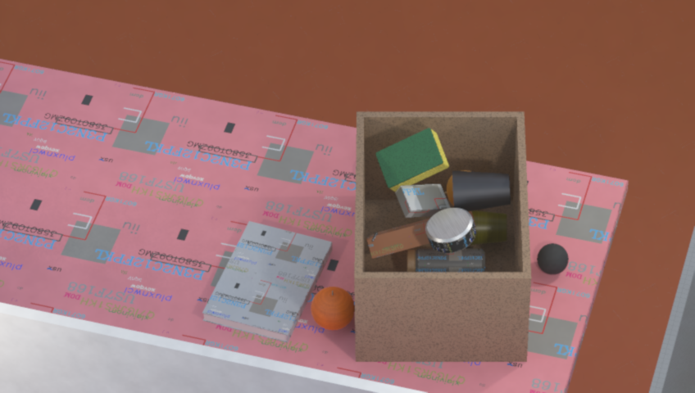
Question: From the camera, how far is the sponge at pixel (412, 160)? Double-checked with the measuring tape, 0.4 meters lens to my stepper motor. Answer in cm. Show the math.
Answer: Physical size ≈ 11.5 cm
Endpoints: (383, 173), (441, 146)
Apparent size = sqrt((441 - 383)^2 + (173 - 146)^2) = 64 px
Focal length ≈ 2910 px
Depth = focal length * physical size / apparent size = 2910 * 11.5 / 64 = 522.9 cm
